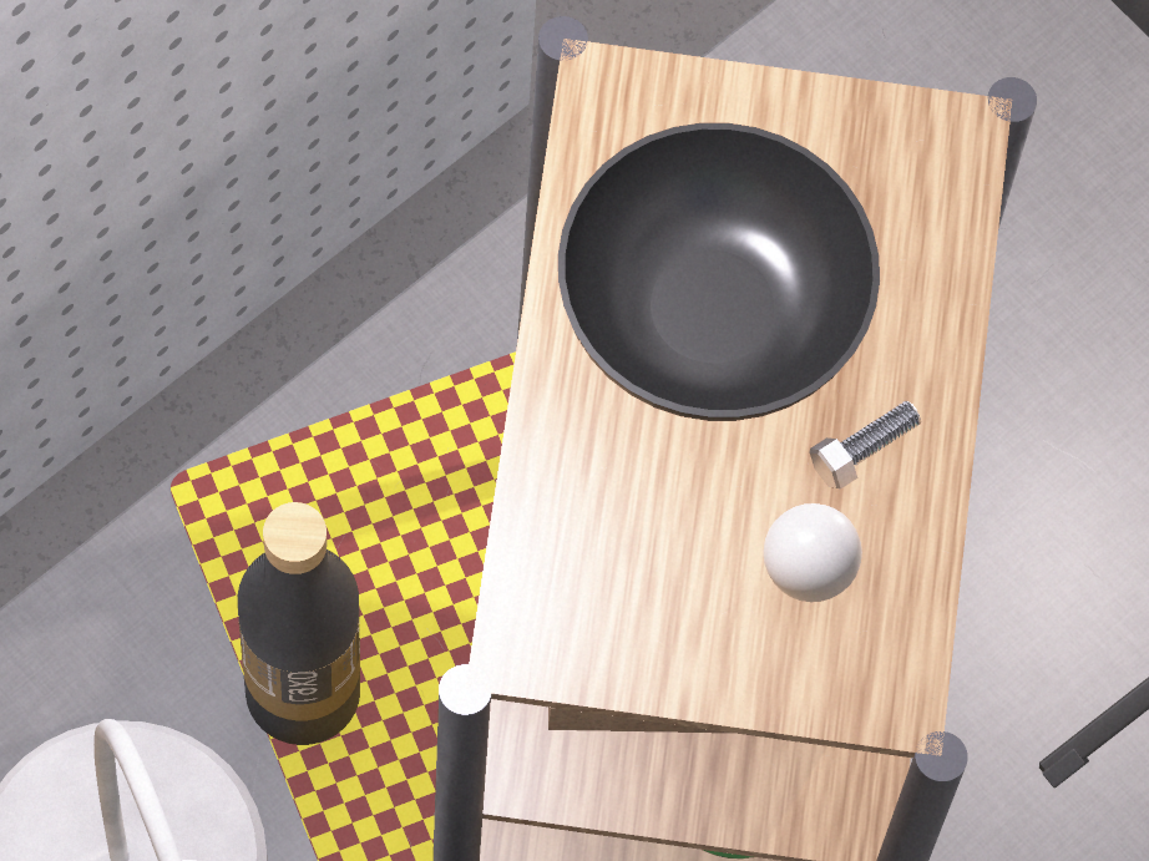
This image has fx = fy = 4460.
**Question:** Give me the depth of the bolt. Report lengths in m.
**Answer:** 1.83 metres

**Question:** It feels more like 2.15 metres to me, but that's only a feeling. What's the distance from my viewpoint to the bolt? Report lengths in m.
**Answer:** 1.83 metres

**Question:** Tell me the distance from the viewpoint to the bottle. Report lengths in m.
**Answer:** 2.17 metres

